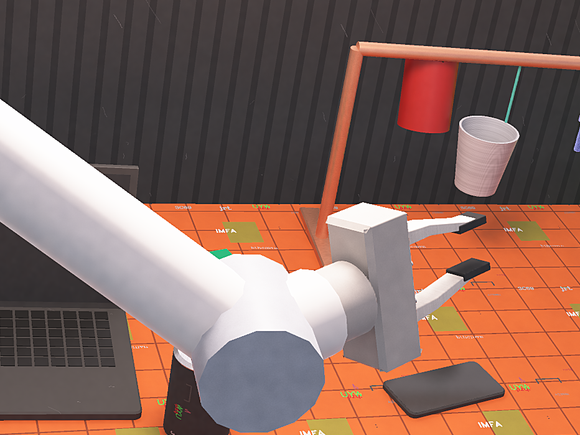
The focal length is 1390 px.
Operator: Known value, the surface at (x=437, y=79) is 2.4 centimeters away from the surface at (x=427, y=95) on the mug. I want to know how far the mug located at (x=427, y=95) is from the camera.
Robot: The depth of the mug located at (x=427, y=95) is 183.5 centimeters.
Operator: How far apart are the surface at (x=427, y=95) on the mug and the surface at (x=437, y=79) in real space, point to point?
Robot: The vector from the surface at (x=427, y=95) on the mug to the surface at (x=437, y=79) has a length of 2.4 centimeters.
